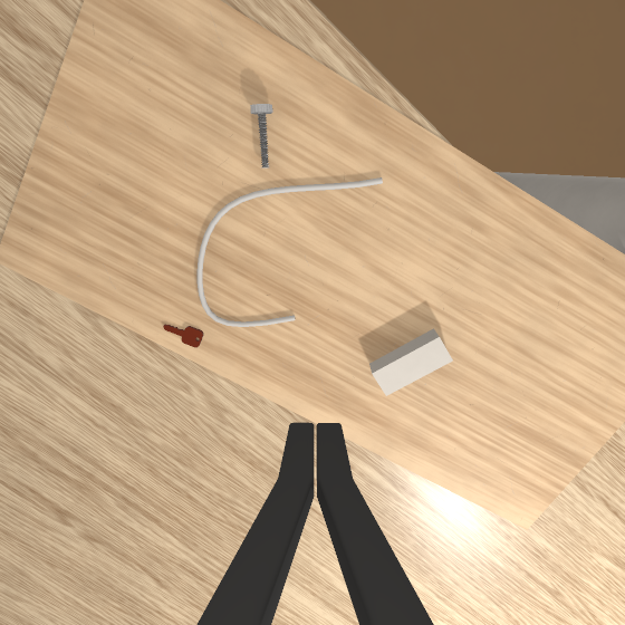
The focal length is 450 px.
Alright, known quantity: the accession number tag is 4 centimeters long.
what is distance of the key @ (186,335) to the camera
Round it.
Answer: 47 centimeters
